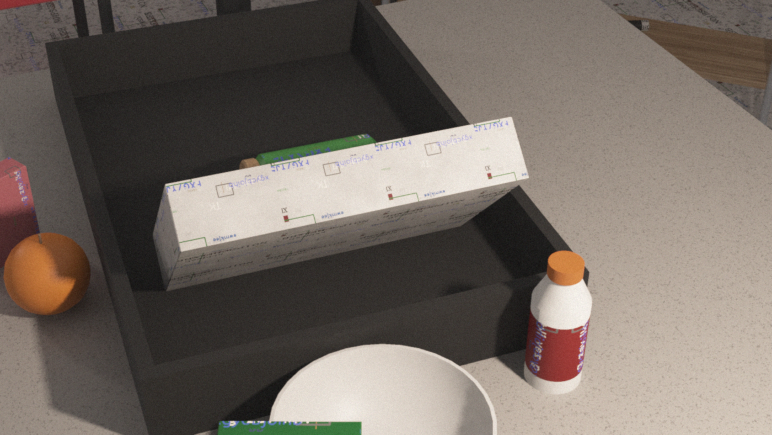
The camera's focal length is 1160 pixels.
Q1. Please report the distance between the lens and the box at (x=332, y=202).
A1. 38.3 inches.

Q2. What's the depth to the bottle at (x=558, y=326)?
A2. 38.2 inches.

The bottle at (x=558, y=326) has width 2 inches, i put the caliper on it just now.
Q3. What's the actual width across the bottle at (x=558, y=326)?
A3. 2 inches.

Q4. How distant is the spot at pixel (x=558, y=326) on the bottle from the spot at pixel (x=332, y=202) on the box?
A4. 8.6 inches.

